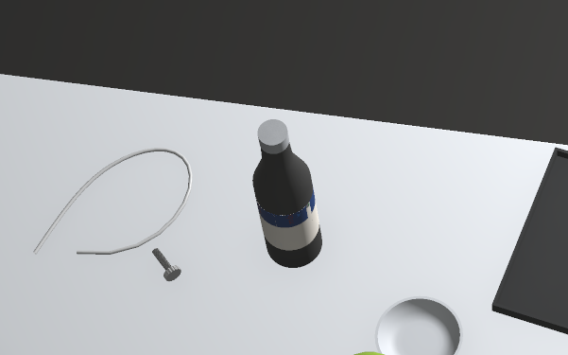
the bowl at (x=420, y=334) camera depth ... 263 cm
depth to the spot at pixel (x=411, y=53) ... 389 cm
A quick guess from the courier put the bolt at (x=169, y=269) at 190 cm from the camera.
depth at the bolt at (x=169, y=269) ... 268 cm
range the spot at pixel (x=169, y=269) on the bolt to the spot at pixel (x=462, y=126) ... 121 cm
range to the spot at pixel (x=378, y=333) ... 262 cm
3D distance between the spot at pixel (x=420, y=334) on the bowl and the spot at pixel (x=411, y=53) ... 130 cm
